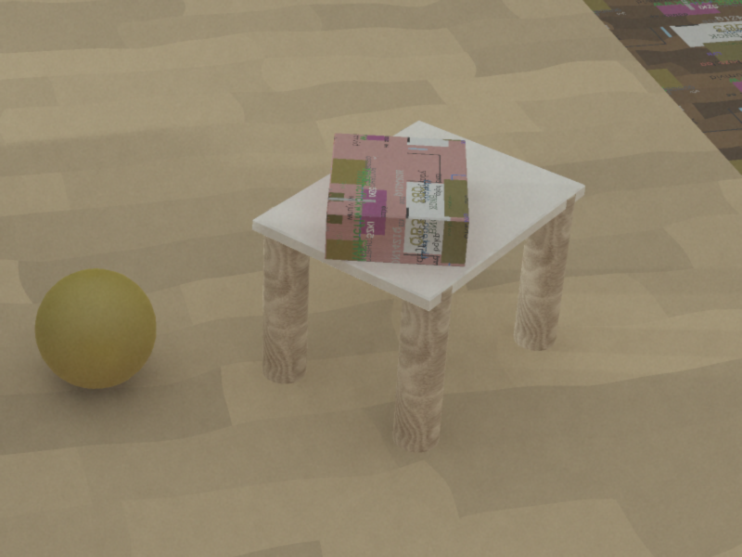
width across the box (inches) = 2.8
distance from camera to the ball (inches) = 32.7
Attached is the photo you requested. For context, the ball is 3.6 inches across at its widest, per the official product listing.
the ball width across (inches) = 3.6
